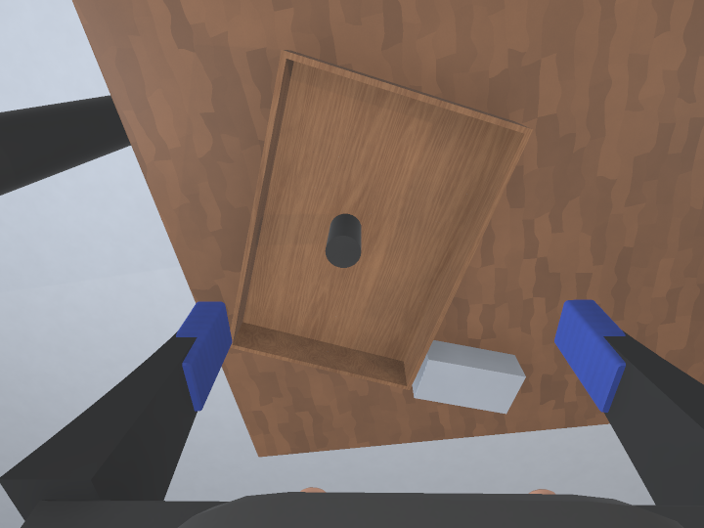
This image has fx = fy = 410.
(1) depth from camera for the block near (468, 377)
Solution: 40.2 cm from the camera.
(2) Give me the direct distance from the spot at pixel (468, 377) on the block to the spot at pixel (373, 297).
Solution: I'd say 12.4 cm.
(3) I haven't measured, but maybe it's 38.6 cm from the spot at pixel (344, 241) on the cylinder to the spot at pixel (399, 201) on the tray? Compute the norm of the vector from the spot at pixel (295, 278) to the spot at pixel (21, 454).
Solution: About 212.4 cm.
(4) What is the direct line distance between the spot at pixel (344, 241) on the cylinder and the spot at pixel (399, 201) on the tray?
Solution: Approximately 6.9 cm.
